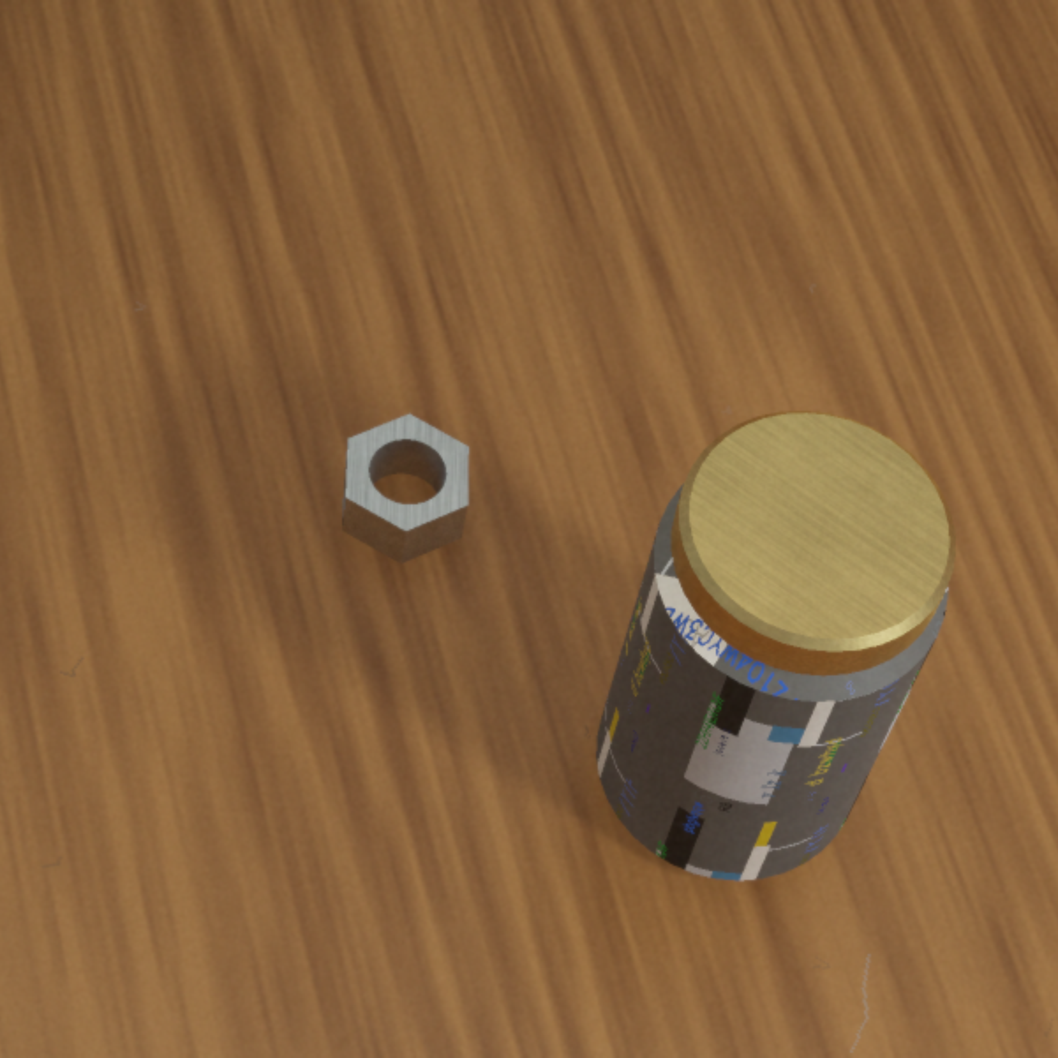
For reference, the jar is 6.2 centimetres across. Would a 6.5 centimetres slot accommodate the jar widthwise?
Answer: yes
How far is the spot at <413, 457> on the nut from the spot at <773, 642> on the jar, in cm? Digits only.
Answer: 16.3
